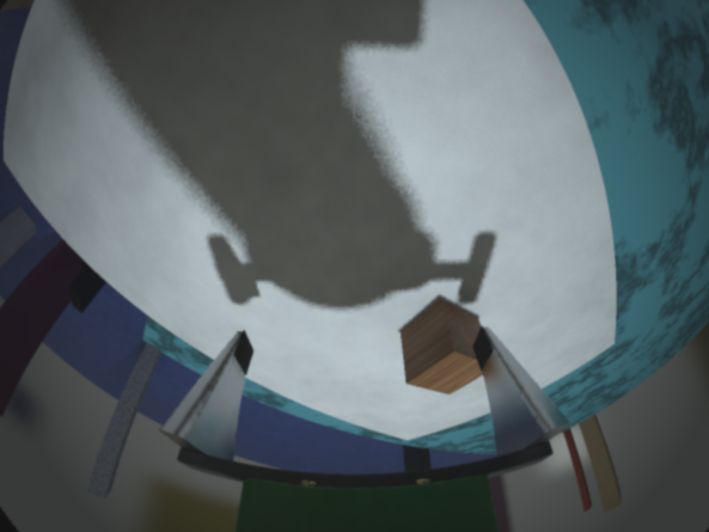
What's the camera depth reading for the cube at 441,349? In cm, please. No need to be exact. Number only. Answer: 13
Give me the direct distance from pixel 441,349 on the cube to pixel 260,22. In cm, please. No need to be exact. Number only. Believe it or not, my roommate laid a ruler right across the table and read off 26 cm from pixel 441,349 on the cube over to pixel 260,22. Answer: 26
